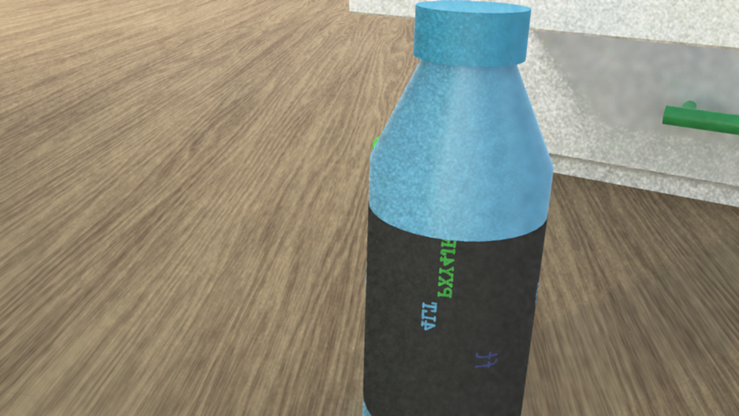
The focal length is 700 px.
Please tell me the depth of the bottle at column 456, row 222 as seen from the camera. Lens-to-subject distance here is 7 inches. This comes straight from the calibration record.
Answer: 7 inches.
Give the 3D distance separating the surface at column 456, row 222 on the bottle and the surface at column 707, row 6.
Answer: Approx. 4.8 inches.
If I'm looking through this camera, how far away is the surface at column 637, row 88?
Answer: Approx. 17.1 inches.
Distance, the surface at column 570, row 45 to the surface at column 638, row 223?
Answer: Approx. 4.8 inches.
